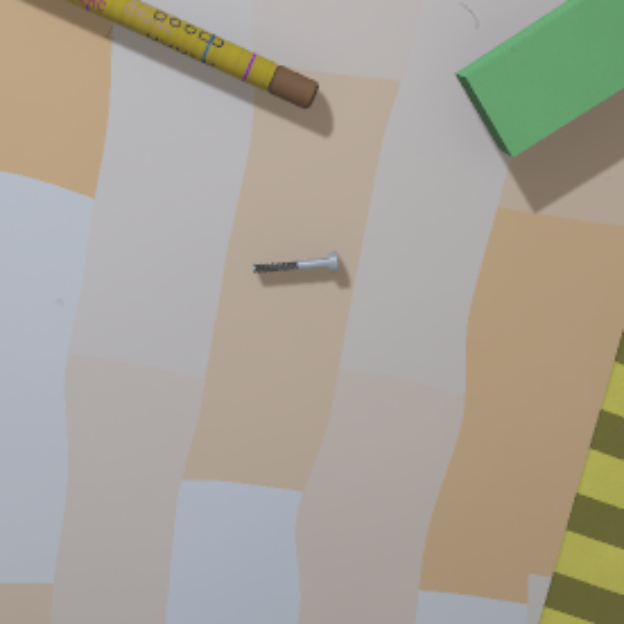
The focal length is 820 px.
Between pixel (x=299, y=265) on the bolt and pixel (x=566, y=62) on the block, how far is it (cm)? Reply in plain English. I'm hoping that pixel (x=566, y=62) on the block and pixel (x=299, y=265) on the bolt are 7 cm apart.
Around 9 cm.

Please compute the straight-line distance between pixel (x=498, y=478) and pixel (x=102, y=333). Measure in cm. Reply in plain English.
That's roughly 13 cm.

